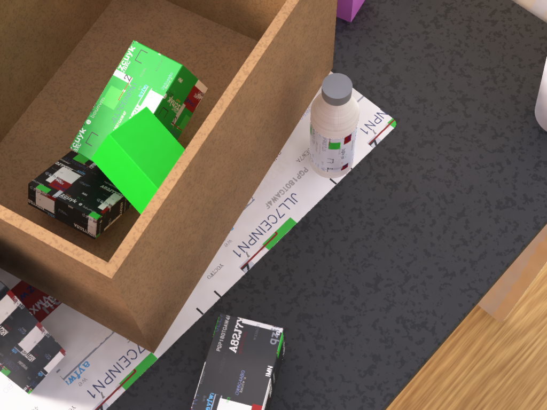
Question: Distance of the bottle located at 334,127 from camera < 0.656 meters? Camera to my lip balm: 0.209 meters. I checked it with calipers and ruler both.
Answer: No.

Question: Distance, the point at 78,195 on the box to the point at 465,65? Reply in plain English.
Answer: Estimated: 0.479 meters.

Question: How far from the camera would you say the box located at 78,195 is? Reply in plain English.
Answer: It's 0.888 meters away.

